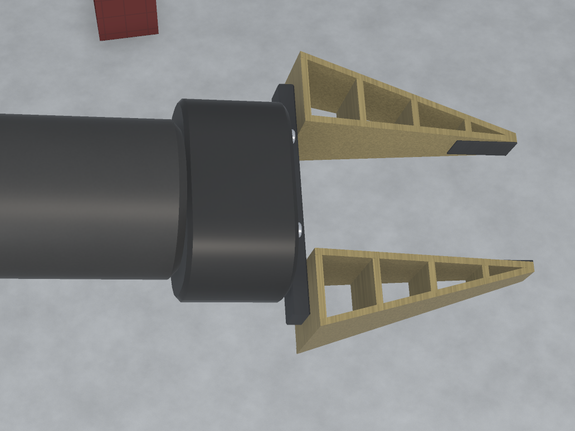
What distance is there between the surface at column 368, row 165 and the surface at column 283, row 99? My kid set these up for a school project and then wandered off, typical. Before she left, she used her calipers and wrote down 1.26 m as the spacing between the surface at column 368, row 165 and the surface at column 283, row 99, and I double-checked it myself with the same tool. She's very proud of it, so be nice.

1.26 m

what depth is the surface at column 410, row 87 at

1.723 m

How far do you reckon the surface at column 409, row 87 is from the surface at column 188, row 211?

1.403 m

